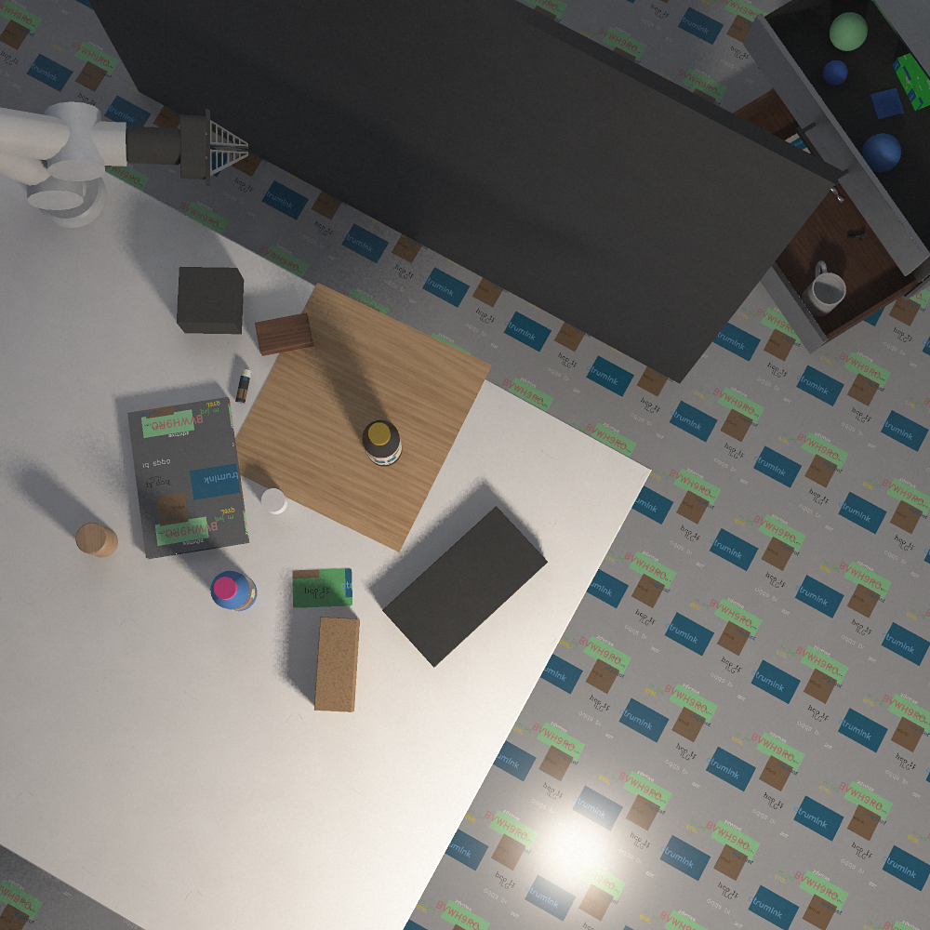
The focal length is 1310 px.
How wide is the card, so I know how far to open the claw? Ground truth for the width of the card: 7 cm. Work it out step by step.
True size = 7.0 cm (your figure)
There's nothing to calculate: the width is 7.0 cm.
